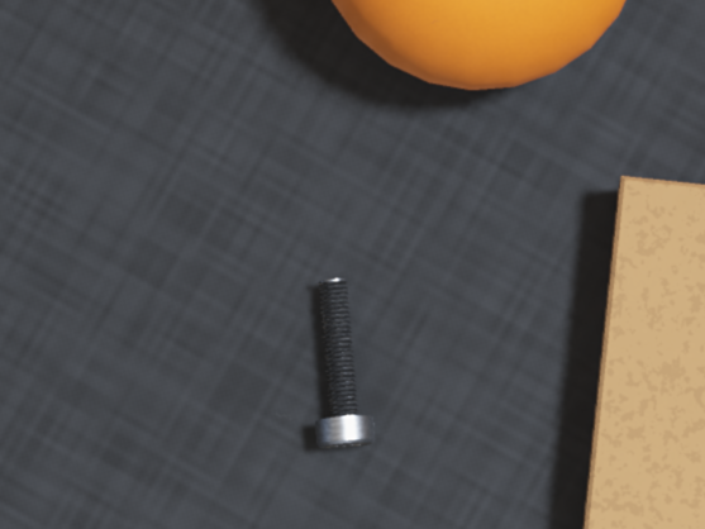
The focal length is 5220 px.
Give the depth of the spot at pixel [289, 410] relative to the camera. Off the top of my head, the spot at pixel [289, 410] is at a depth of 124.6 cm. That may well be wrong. 102.8 cm
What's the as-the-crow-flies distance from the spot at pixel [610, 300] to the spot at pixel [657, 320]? 1 cm
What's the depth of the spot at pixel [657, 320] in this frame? 100.8 cm
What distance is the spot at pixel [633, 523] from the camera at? 100.4 cm
